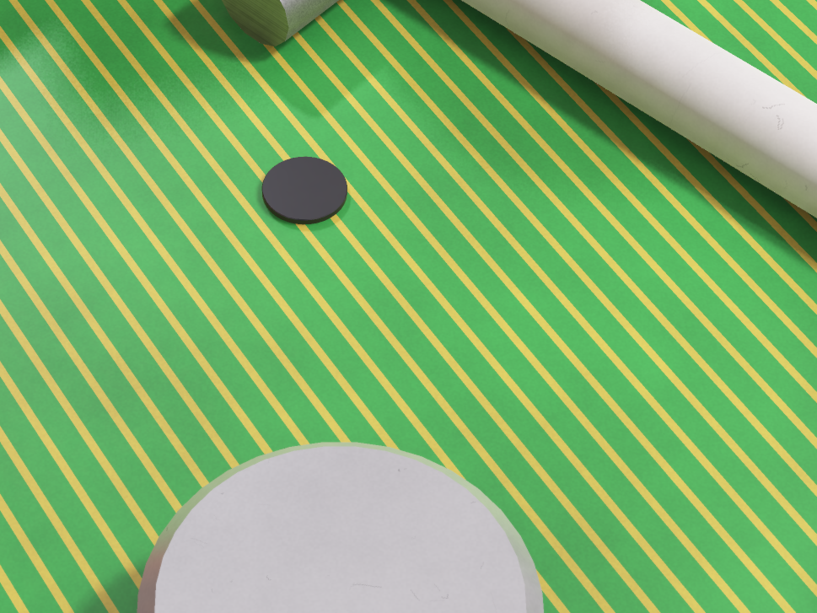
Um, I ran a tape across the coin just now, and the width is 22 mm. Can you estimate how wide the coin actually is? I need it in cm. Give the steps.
Physical size ≈ 2.2 cm (as stated)
Answer: 2.2 cm
